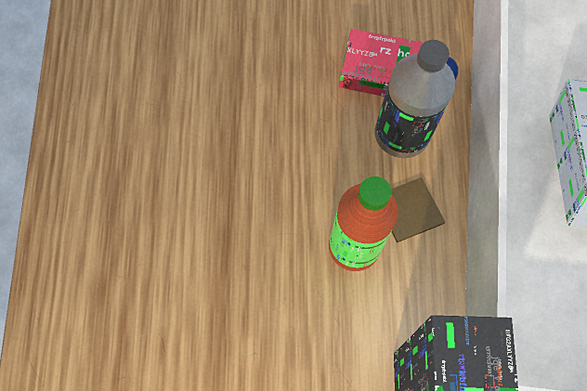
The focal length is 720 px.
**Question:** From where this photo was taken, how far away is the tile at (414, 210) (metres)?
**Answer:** The camera is 0.848 m from the tile at (414, 210).

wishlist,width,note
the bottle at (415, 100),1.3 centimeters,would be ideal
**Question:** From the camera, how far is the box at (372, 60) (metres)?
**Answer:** The camera is 0.891 m from the box at (372, 60).

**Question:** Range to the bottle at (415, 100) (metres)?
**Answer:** The camera is 0.757 m from the bottle at (415, 100).

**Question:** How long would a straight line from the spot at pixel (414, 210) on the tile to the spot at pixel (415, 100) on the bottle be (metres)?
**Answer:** Somewhere around 0.147 m.

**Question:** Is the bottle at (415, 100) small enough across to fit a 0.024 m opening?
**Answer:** Nope.

